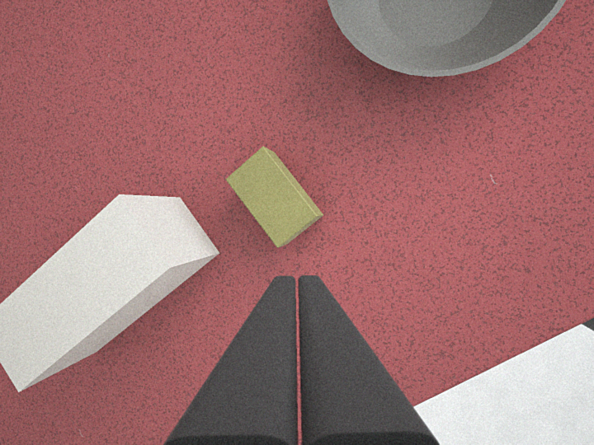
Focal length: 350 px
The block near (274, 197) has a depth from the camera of 21cm.
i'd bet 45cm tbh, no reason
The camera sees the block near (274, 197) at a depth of 21cm.
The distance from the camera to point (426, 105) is 21cm.
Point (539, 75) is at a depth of 20cm.
